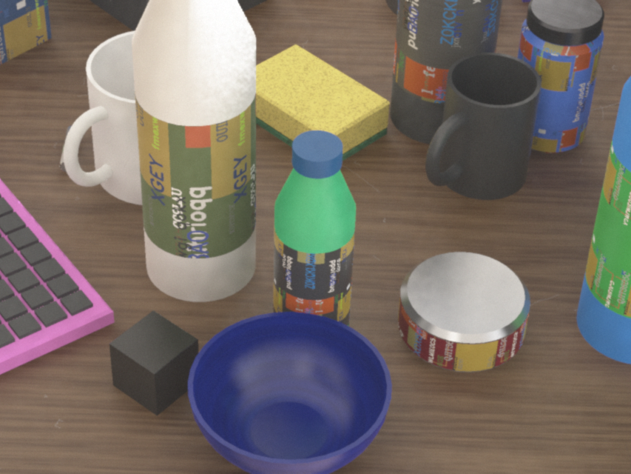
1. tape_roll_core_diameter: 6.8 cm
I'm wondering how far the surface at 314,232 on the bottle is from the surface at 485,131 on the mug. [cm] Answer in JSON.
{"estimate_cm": 21.1}
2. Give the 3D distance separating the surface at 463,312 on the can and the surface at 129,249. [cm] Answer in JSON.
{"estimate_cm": 24.6}
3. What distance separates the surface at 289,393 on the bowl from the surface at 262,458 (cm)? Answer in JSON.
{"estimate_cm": 9.8}
